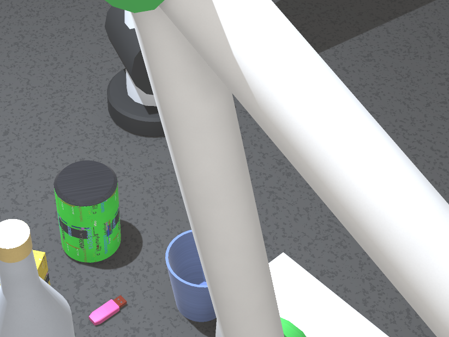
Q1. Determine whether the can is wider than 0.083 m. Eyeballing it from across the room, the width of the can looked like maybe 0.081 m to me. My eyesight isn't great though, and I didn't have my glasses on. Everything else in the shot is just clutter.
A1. No.

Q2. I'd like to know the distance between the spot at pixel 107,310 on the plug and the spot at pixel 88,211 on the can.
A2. 0.117 m.

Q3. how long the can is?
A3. 0.126 m.

